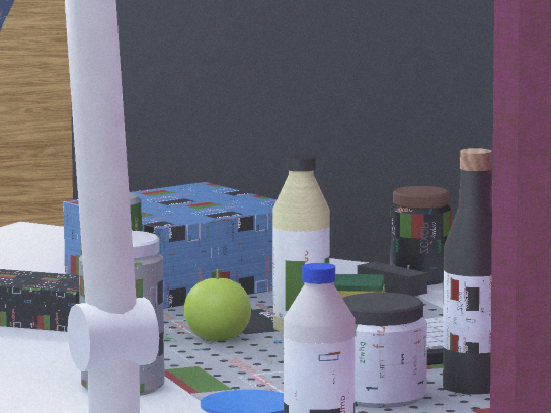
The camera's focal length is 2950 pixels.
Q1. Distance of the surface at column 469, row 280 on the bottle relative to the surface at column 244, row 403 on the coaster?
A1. 0.24 m.

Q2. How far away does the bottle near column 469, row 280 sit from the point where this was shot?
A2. 2.8 m.

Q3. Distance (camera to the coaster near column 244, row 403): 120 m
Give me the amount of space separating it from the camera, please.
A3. That 120 m doesn't fit this picture. I'd estimate 2.77 m.

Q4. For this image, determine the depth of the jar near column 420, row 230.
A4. 3.27 m.

